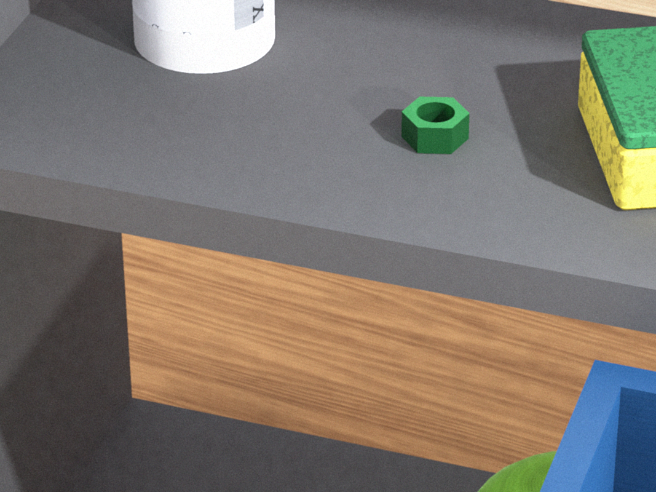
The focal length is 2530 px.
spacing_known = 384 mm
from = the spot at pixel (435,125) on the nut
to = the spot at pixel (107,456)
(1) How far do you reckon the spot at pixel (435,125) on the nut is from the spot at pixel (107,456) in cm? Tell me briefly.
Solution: It comes to 38.4 centimetres.
